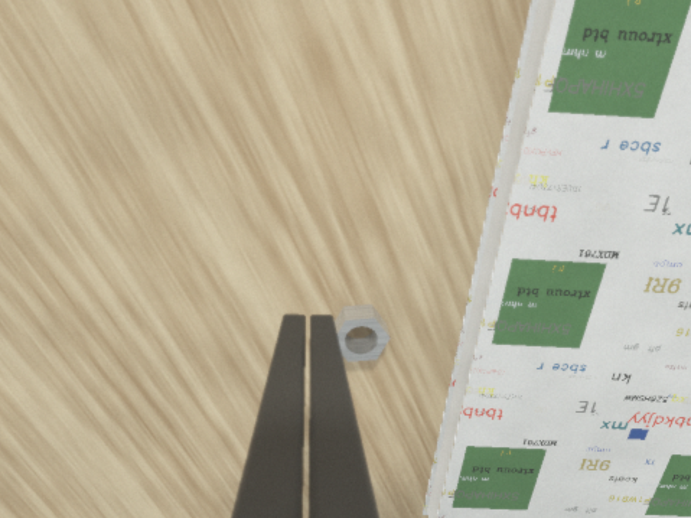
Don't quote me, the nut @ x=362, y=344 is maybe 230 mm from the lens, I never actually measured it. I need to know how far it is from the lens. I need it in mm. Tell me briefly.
It's about 178 mm away.

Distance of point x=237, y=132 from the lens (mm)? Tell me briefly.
146 mm, roughly.

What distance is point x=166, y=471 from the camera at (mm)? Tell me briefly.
Roughly 202 mm from the viewpoint.

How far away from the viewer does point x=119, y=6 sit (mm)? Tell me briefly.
129 mm, roughly.

